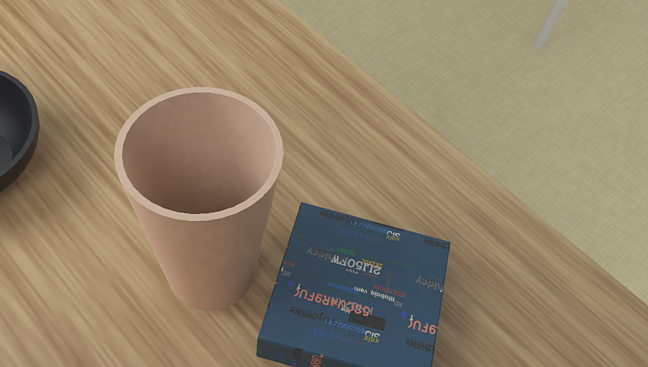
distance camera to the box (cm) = 31.6
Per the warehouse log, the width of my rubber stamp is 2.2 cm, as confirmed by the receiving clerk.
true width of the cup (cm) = 6.3
